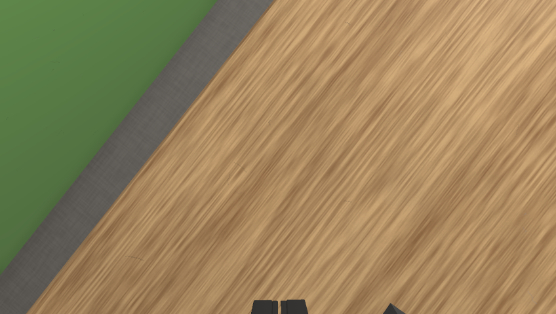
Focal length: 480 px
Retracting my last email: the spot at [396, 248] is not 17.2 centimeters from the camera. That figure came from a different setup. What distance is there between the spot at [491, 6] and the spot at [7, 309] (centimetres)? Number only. 110.9
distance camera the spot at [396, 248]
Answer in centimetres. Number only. 23.2
